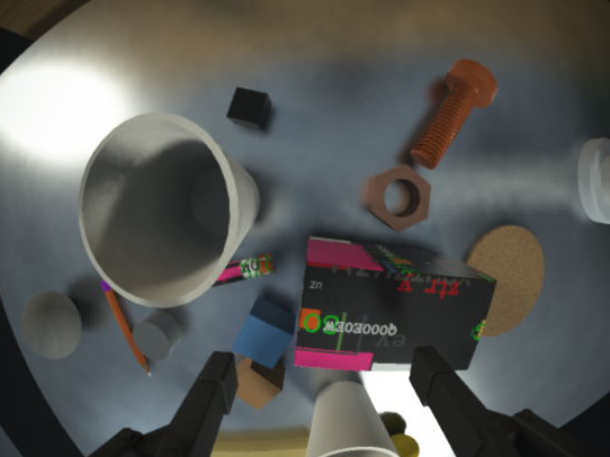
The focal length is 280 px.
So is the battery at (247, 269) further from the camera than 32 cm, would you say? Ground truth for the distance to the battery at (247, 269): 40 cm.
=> yep
